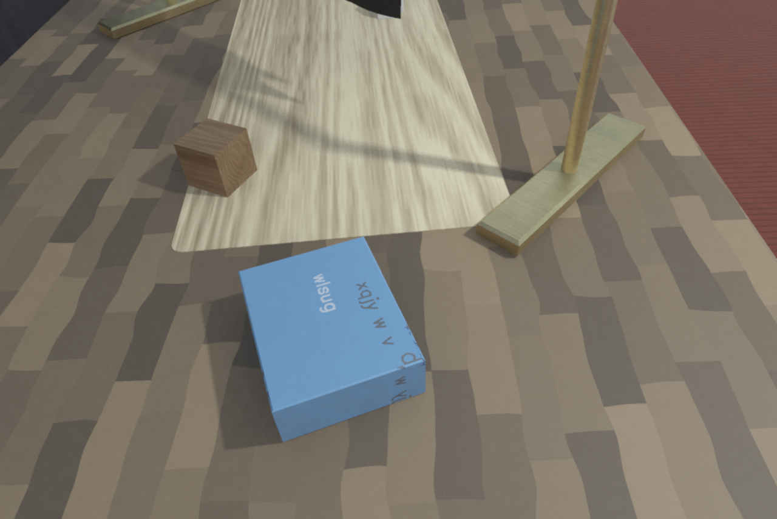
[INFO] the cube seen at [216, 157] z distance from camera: 357mm
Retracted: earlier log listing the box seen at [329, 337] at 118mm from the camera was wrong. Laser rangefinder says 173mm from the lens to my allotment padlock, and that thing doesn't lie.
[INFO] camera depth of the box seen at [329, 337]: 258mm
